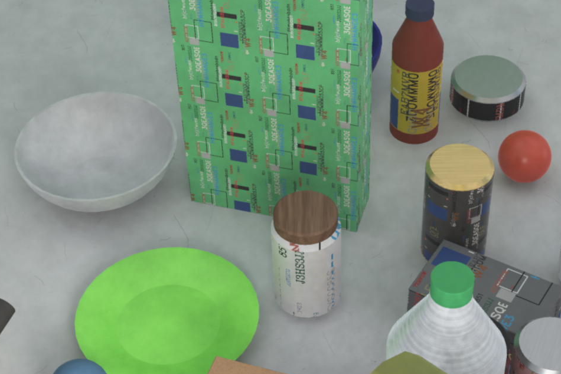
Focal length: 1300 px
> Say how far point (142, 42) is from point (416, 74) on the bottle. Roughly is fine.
15 inches
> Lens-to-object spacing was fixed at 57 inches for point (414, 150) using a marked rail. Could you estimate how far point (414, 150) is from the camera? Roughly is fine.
57 inches
